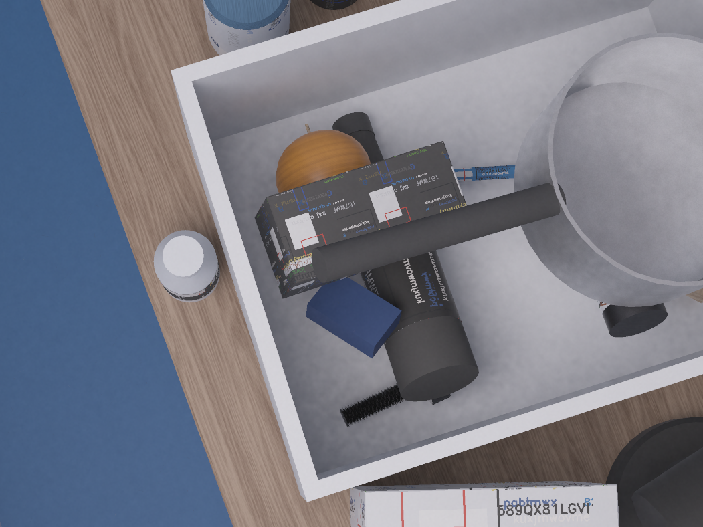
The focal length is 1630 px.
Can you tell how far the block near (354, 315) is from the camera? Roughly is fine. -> roughly 118 cm
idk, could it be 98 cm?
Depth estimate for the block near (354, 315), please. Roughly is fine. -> roughly 118 cm
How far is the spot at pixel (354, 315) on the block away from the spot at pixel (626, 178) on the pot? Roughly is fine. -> roughly 22 cm
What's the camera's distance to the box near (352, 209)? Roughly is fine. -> roughly 112 cm
